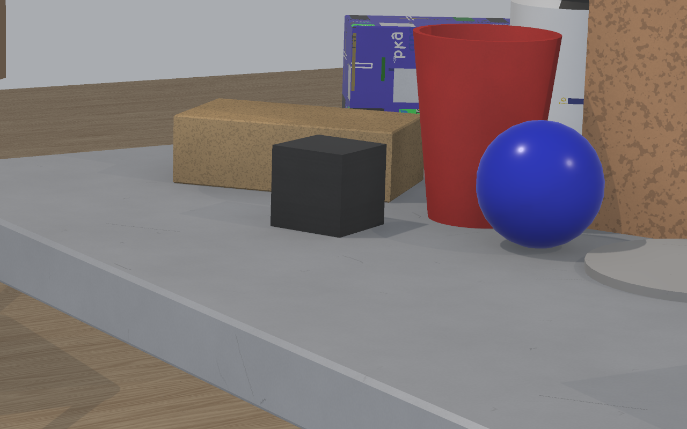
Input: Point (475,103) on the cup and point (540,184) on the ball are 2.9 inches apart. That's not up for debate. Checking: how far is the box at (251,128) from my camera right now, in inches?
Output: 43.5
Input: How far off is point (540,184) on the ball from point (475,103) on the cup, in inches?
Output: 2.9
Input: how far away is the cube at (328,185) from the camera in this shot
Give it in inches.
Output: 39.4
